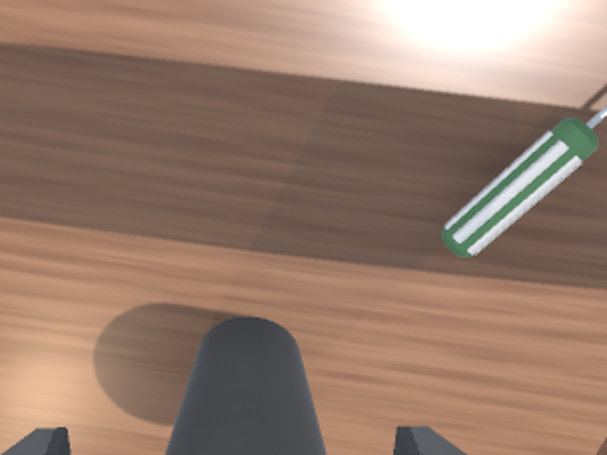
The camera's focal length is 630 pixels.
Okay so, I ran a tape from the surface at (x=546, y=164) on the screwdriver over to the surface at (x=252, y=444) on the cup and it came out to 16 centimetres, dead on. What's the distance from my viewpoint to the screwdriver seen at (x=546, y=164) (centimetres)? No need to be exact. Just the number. 27
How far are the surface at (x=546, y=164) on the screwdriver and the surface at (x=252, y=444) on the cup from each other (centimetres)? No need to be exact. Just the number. 16
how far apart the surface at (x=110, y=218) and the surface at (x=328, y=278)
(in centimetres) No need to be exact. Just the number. 11
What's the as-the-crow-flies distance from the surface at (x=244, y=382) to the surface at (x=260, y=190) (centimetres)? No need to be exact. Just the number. 9
